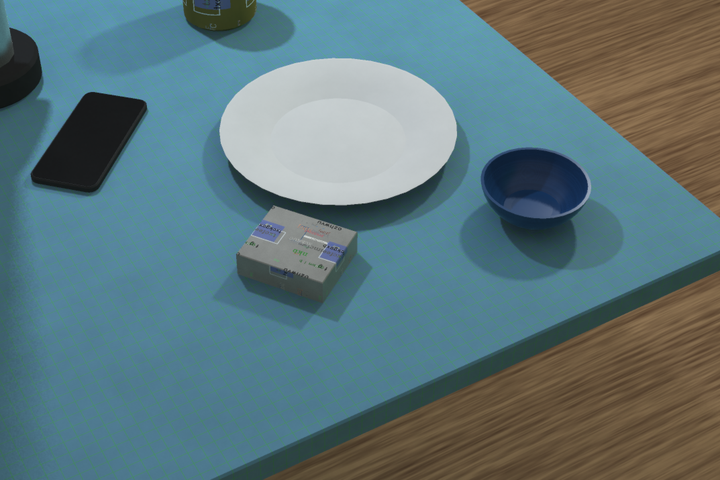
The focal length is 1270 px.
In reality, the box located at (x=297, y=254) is 0.094 meters wide.
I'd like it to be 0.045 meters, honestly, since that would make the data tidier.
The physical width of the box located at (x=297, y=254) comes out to 0.094 meters.
